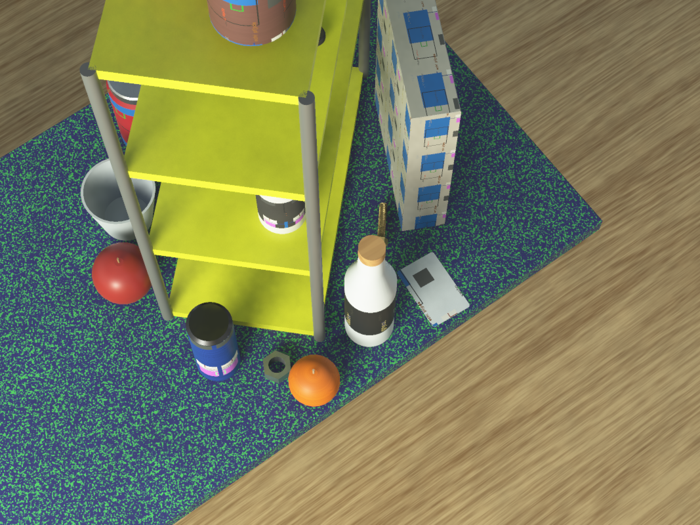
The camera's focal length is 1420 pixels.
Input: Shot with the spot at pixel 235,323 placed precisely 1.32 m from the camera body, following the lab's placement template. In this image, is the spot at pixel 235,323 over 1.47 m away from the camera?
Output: nope
